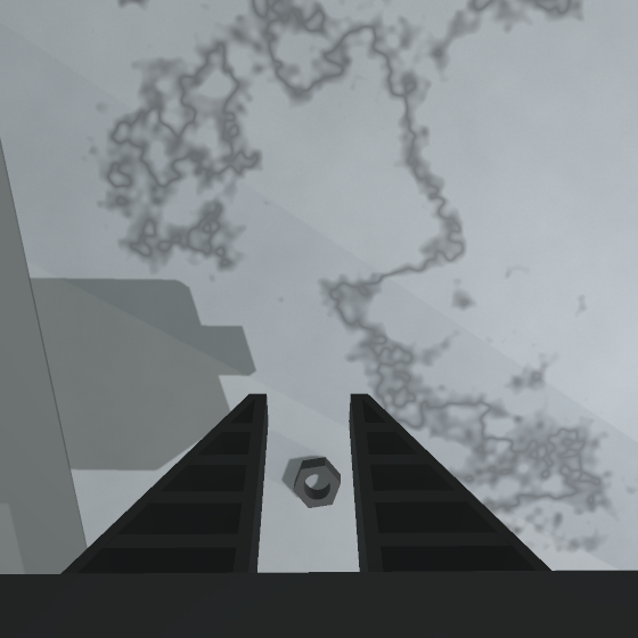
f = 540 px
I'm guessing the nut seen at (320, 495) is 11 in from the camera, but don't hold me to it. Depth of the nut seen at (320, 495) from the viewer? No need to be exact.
About 10 in.
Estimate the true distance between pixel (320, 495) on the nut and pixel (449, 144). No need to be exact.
About 7 in.
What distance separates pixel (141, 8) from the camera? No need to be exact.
About 9 in.
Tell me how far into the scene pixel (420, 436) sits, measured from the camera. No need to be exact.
About 10 in.
